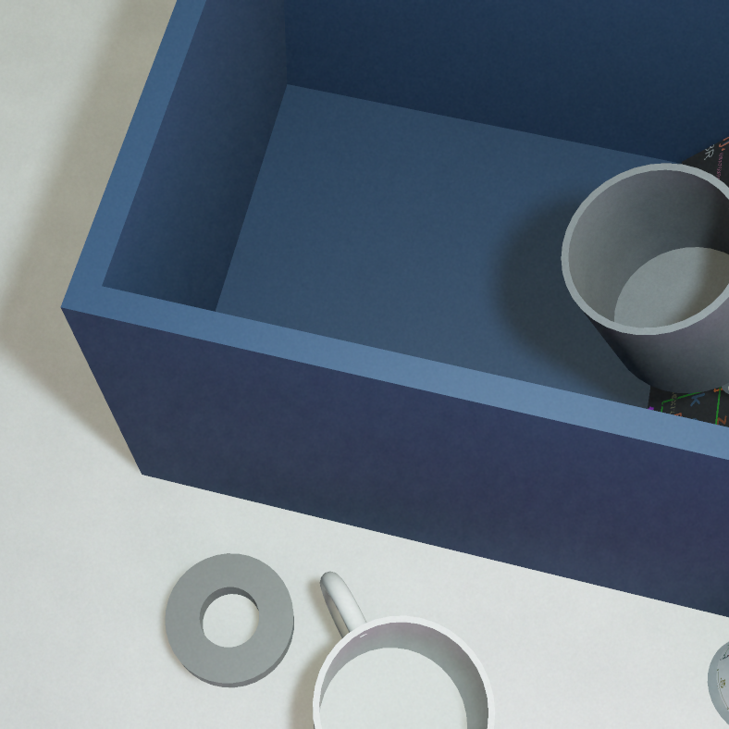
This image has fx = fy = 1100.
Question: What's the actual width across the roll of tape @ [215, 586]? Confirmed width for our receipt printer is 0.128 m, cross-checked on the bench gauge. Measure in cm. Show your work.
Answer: Depth: about 58.6 cm
Endpoints: (165, 620), (293, 620)
Size in pixels = 293 - 165 = 128 px
Actual size = depth * size in pixels / focal length = 58.6 * 128 / 1100 = 6.8 cm
